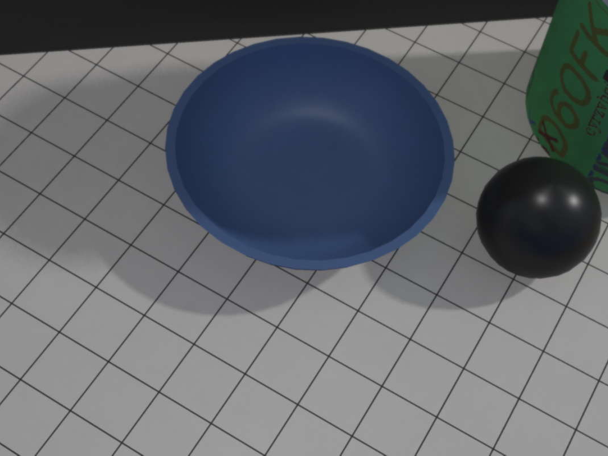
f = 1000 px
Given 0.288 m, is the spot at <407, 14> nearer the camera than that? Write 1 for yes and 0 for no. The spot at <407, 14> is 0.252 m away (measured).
1

